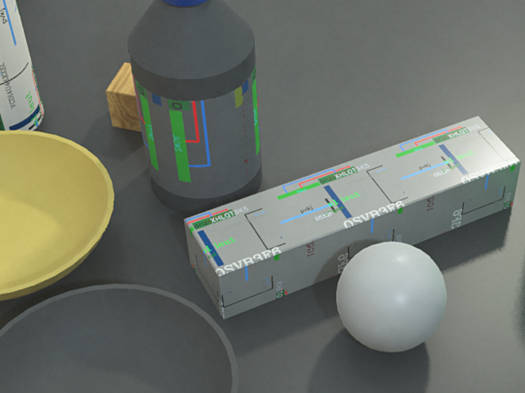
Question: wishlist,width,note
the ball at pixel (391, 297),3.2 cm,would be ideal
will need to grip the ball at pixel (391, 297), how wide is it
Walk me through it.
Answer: Distance from the camera: about 52.5 cm
Endpoints: (336, 296), (446, 296)
Span in the image = 446 - 336 = 110 px
Focal length: about 1050 px
True span = distance from the camera * span in the image / focal length = 52.5 * 110 / 1050 = 5.5 cm
